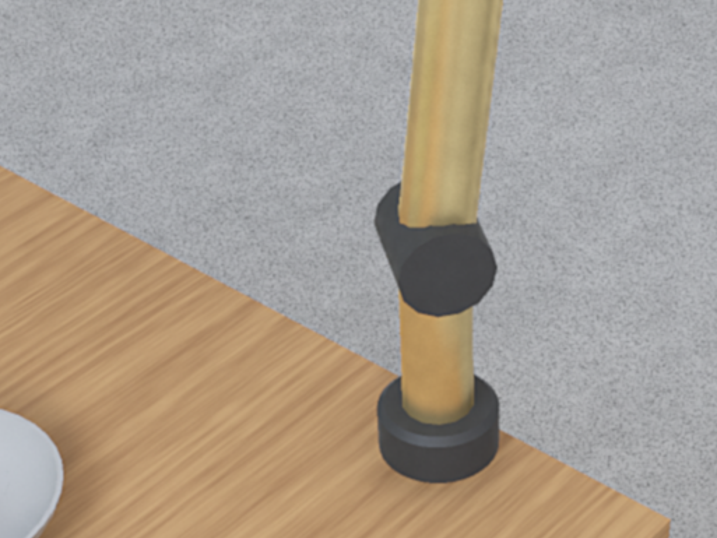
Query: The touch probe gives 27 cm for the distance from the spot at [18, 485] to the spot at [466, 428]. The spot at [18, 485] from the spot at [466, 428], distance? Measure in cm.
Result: 27
